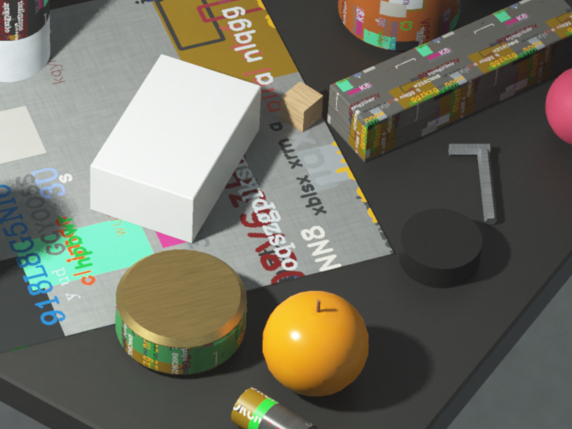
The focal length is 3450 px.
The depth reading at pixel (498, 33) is 241 centimetres.
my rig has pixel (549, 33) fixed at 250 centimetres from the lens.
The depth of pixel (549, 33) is 250 centimetres.
